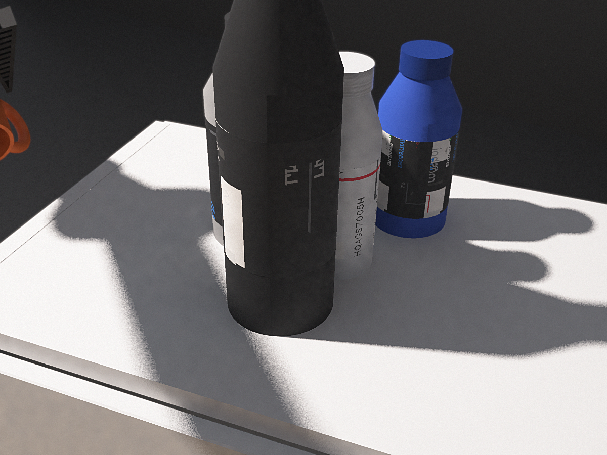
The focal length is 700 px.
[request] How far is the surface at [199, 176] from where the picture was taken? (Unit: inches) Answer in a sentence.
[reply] It's about 20.1 inches away.
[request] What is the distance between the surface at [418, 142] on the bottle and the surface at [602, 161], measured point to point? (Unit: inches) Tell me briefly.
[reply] approx 106.2 inches
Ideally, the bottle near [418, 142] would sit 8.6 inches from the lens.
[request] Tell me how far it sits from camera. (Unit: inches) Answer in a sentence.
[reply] It's 16.2 inches away.
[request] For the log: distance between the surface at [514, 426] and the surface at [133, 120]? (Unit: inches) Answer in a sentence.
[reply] I get 116.4 inches.
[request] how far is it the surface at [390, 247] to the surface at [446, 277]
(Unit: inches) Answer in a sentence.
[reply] That's roughly 1.7 inches.
